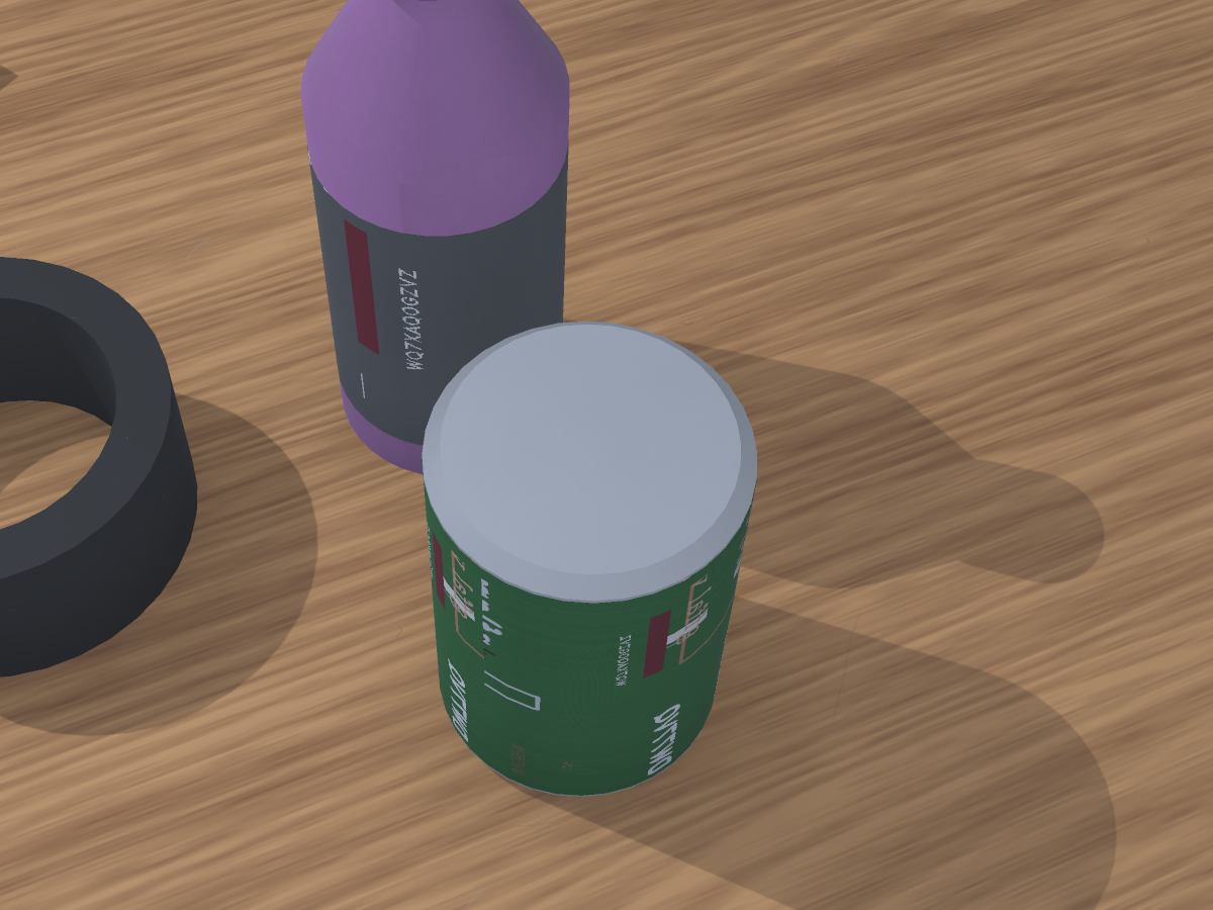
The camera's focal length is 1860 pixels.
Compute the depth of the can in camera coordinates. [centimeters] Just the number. 39.1
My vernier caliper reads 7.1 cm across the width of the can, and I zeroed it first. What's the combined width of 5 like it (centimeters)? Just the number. 35.5
